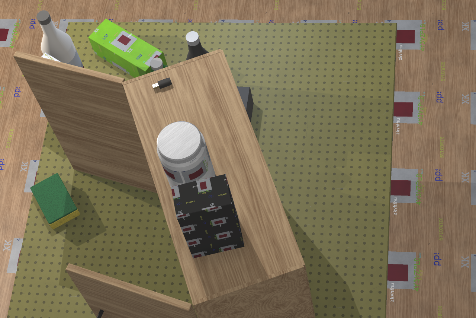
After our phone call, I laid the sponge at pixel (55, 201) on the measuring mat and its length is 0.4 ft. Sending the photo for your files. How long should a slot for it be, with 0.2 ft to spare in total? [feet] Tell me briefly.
It works out to 0.6 ft.
